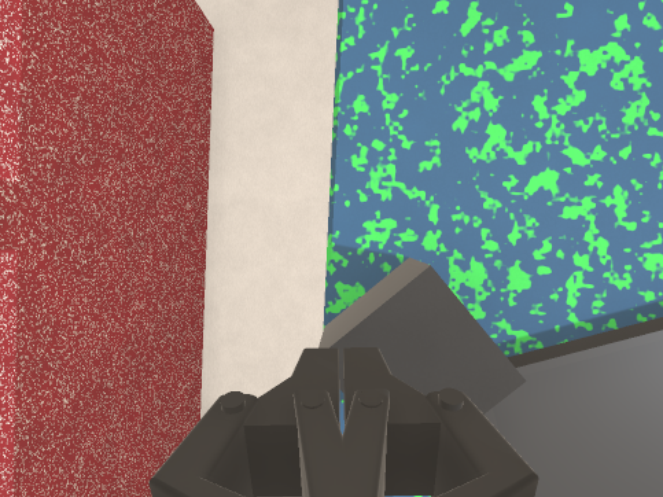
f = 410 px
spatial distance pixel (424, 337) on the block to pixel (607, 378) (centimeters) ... 8.8
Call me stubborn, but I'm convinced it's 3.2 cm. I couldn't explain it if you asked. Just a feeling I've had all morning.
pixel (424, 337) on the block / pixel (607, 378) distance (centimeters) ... 8.8
